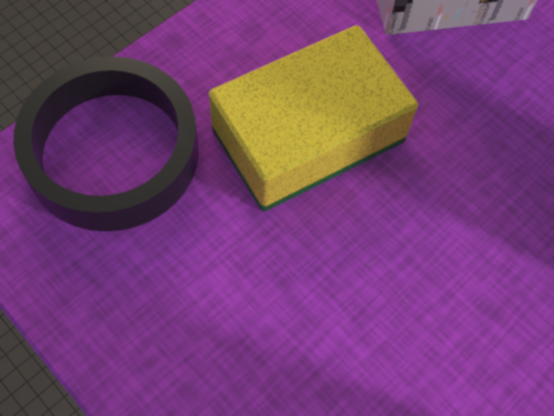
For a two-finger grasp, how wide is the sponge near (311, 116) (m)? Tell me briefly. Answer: The physical width of the sponge near (311, 116) comes out to 0.069 metres.
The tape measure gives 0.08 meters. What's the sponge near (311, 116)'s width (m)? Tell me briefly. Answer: Edge to edge, the sponge near (311, 116) spans 0.08 metres.
